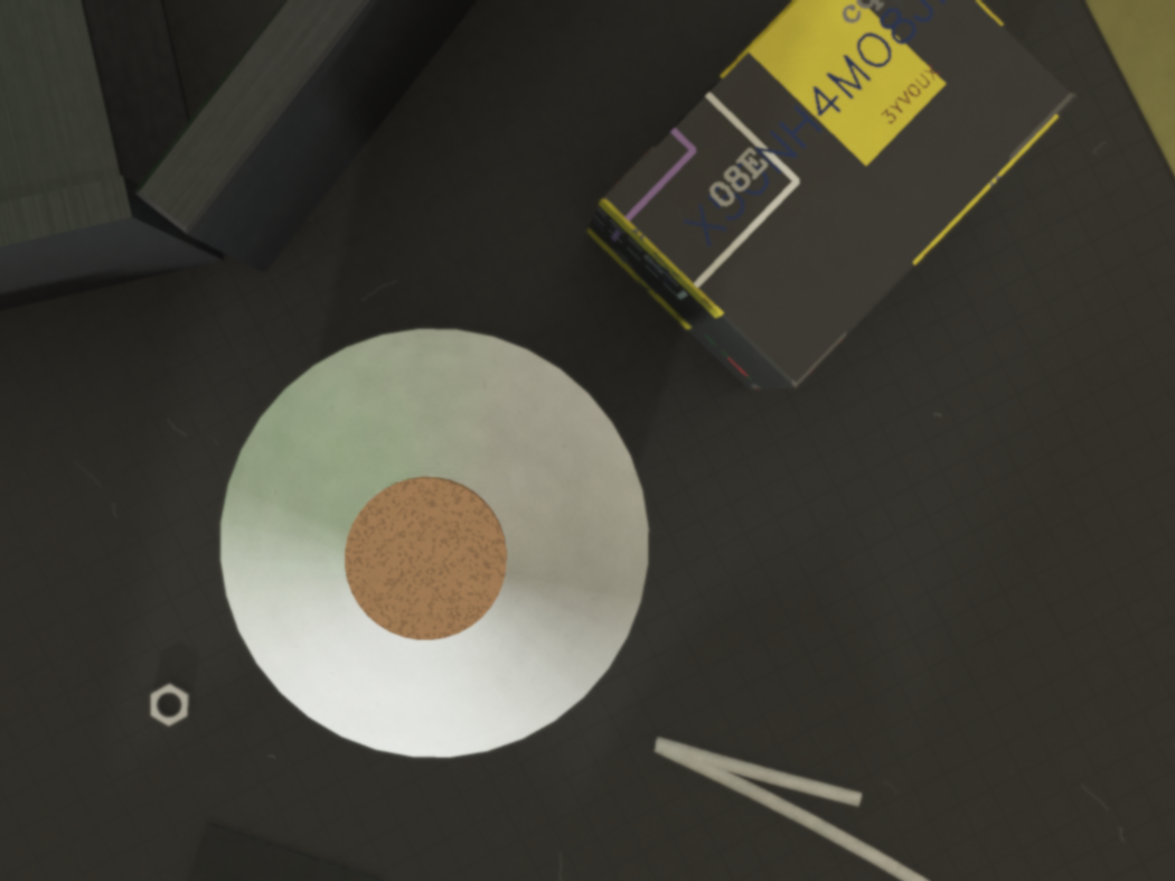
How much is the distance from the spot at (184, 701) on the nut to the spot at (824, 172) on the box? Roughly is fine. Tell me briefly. About 26 cm.
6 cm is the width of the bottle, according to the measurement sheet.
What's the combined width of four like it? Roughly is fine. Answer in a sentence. That would be 24 cm.
